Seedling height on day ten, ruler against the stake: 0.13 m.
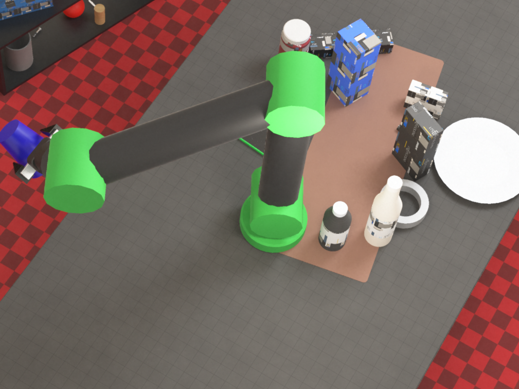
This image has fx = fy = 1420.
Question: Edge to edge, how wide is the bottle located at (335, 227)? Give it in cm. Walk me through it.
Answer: Distance from the camera ≈ 294.4 cm
Opposite edges: (322, 223), (348, 229)
Size in pixels = √((348 - 322)² + (229 - 223)²) = 27 px
Actual size = distance from the camera · size in pixels / focal length = 294.4 · 27 / 1420 = 5.6 cm
